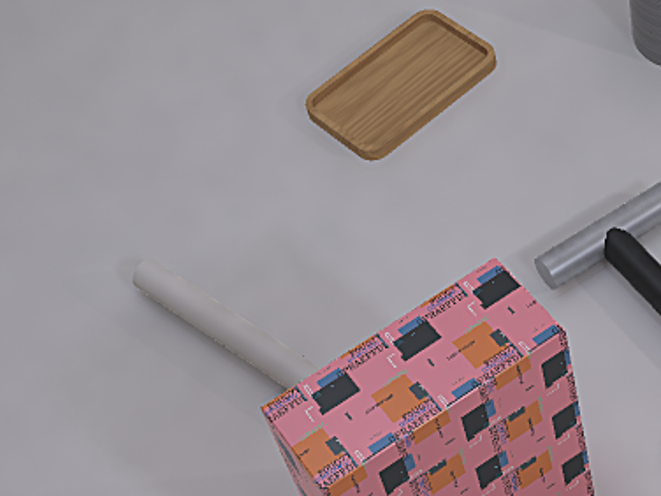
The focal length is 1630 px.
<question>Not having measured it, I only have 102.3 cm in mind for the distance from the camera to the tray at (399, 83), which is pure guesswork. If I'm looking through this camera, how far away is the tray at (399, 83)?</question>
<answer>The camera is separated from the tray at (399, 83) by 132.8 cm.</answer>
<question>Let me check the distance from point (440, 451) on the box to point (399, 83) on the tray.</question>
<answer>A string stretched from point (440, 451) on the box to point (399, 83) on the tray would measure 48.9 cm.</answer>
